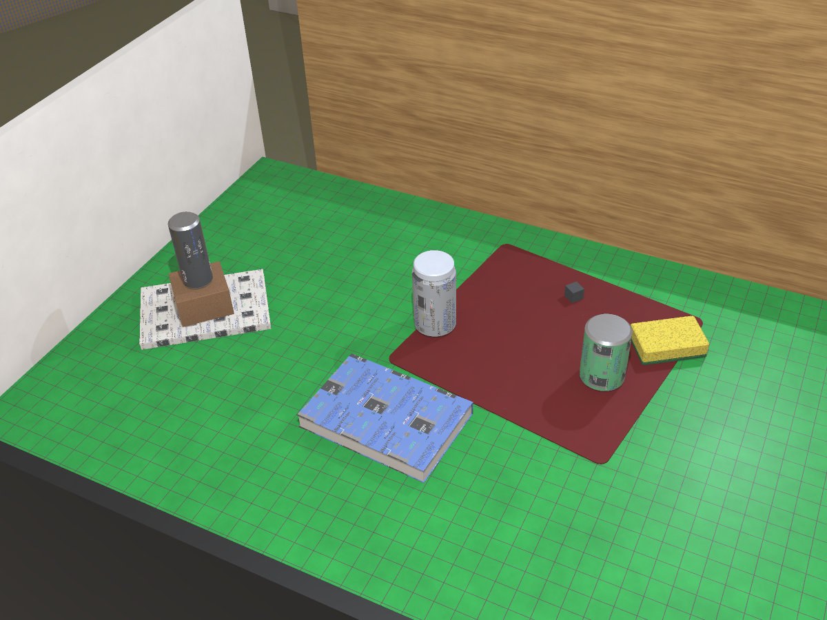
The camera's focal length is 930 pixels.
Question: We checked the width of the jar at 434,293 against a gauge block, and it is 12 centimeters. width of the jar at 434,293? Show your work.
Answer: True size = 12.0 cm (from the question)
No estimate is needed, so the answer is 12.0 cm.
